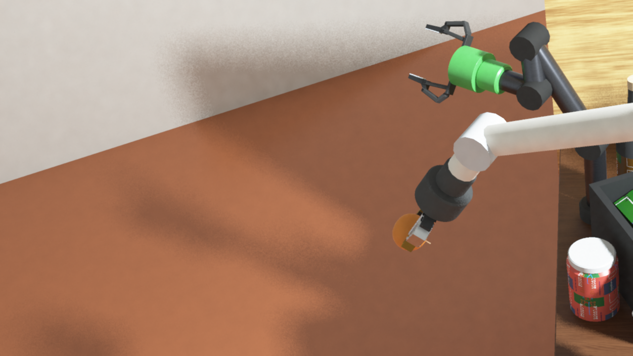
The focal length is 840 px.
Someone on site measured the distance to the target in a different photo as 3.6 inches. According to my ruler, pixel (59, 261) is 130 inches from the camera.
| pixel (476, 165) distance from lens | 50.6 inches |
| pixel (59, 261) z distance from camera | 130 inches |
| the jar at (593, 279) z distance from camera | 55.5 inches |
